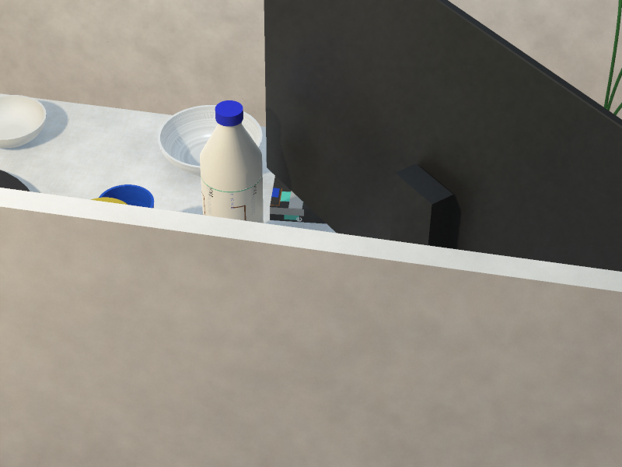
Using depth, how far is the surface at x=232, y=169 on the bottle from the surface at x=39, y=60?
88.8 cm
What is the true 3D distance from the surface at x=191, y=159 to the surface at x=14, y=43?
64.8 cm
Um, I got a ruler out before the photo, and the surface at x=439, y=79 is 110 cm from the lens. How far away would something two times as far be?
220 cm
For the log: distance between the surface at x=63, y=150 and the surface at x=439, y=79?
68 cm
